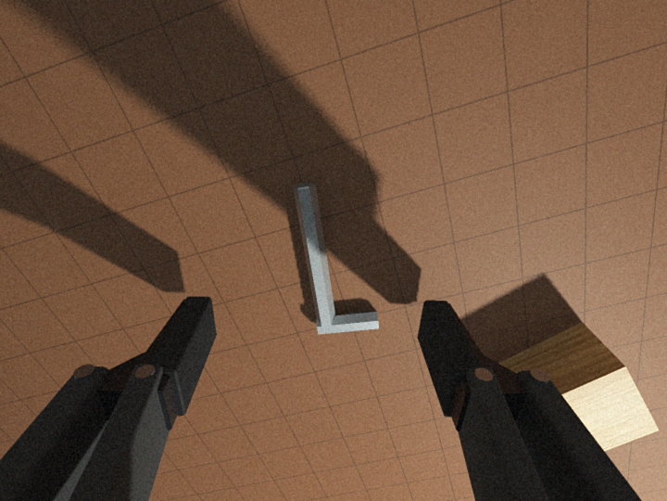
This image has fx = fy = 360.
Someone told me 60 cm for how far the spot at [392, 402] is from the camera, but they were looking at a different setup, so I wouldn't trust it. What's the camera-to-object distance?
Maybe 16.5 cm.
